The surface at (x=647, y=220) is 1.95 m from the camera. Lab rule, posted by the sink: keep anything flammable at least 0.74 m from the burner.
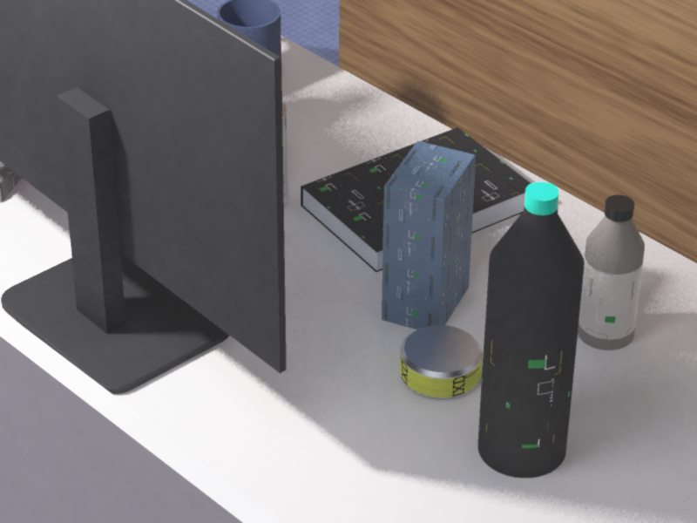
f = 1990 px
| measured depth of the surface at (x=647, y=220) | 1.95 m |
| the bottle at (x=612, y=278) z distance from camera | 1.57 m |
